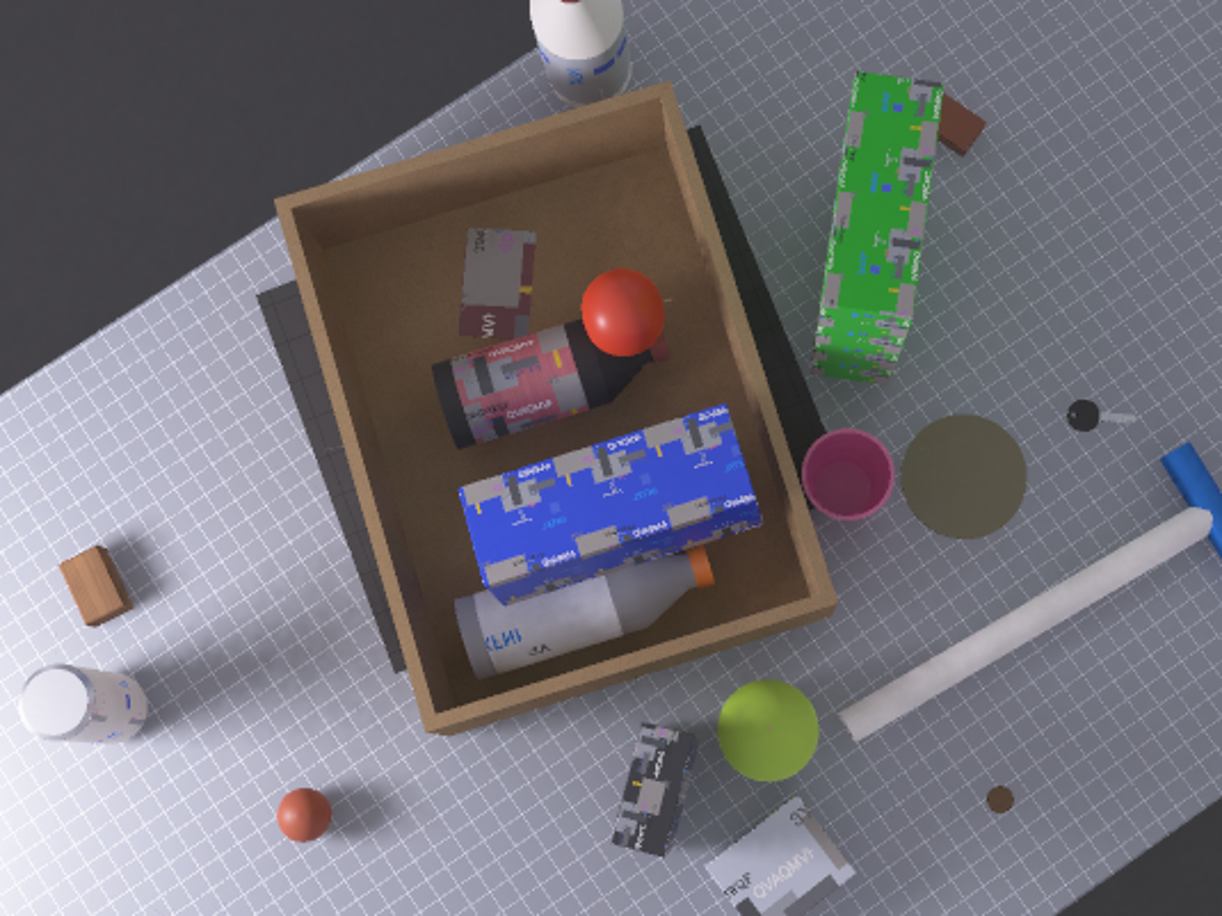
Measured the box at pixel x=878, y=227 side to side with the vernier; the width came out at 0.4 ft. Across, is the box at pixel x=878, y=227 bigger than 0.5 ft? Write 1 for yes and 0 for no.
0

